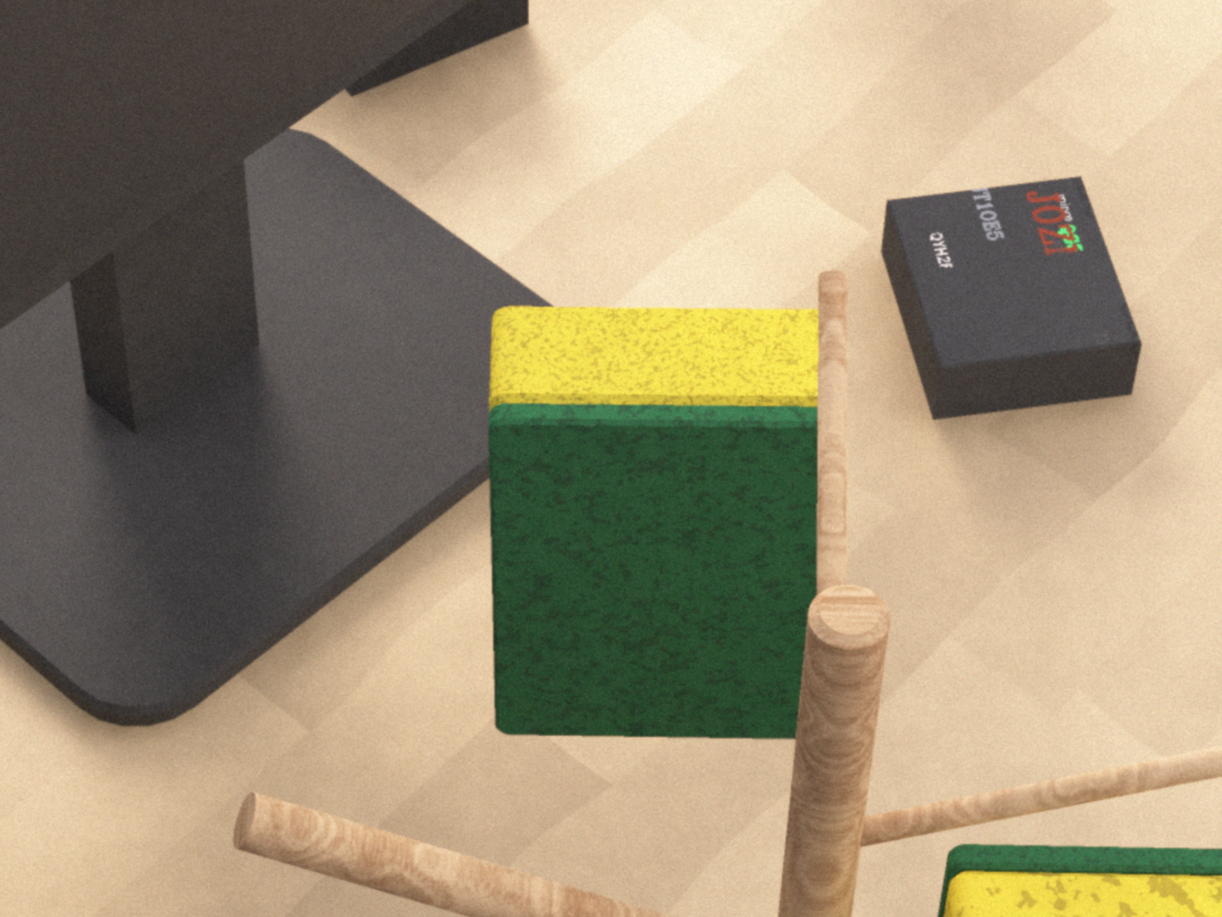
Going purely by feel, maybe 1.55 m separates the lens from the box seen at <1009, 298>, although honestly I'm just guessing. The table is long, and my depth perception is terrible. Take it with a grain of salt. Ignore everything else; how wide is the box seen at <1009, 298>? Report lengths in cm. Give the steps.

Depth ~ 120.5 cm
Endpoints: (900, 311), (1119, 283)
Size in the image = sqrt((1119 - 900)**2 + (311 - 283)**2) = 221 px
Focal length ~ 3640 px
Physical size = depth * size in the image / focal length = 120.5 * 221 / 3640 = 7.3 cm
